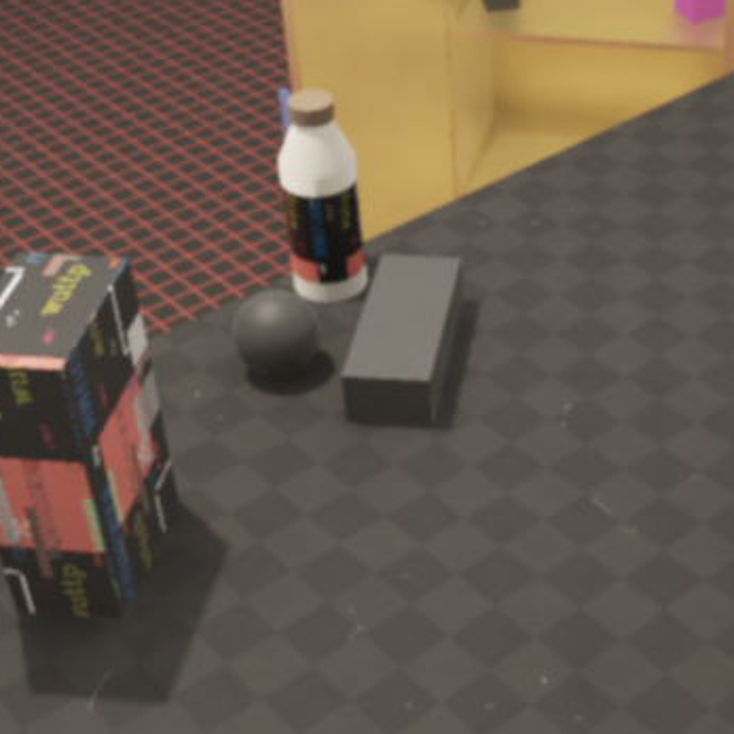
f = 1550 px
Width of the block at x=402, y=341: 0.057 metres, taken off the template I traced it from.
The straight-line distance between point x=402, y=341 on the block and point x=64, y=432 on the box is 0.239 metres.
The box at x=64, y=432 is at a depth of 0.679 metres.
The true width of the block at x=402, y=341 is 0.057 metres.
